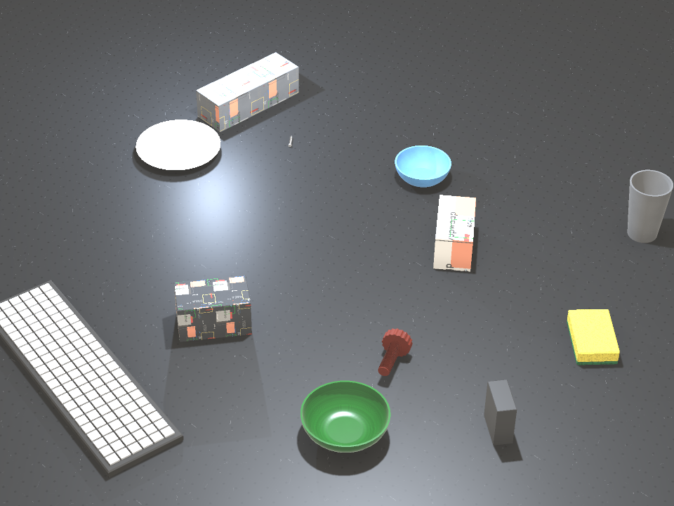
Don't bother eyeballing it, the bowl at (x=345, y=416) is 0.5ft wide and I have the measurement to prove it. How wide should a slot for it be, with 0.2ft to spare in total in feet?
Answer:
0.7ft
